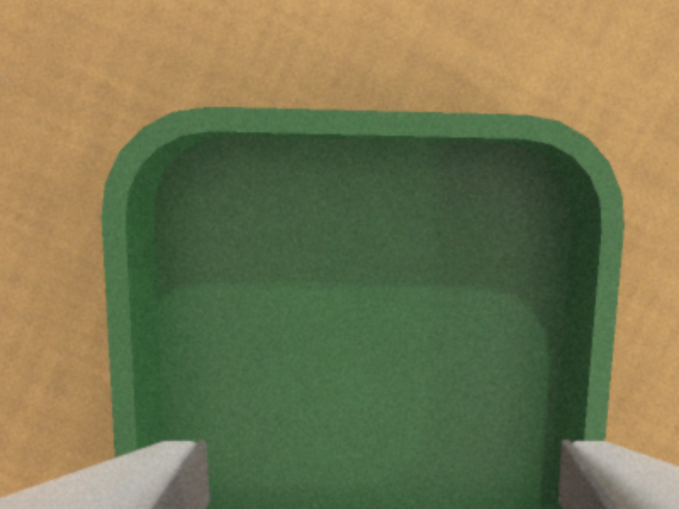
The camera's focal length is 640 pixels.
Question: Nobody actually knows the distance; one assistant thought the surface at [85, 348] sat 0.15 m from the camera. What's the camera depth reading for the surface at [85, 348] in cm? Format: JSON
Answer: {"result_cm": 24.4}

